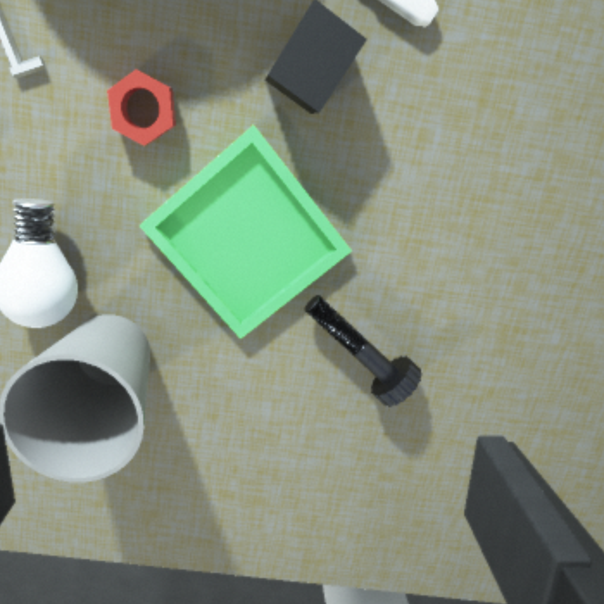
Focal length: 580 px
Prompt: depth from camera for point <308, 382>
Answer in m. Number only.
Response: 0.455

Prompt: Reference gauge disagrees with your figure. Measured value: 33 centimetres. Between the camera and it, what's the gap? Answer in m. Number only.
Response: 0.33

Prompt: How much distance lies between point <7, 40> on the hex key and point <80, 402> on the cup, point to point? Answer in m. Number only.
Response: 0.174

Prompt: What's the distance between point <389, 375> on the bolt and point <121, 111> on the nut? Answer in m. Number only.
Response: 0.185

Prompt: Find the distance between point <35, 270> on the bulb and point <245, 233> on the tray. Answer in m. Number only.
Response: 0.103

